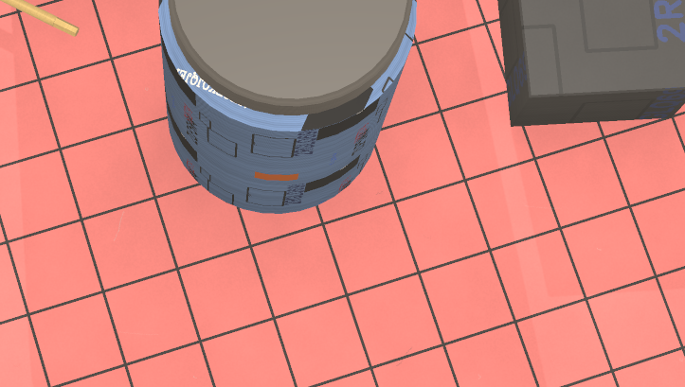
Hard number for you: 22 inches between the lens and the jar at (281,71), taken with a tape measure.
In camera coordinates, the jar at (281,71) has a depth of 22 inches.
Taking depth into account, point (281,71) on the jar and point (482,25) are 7.5 inches apart.
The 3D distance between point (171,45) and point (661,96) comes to 8.6 inches.
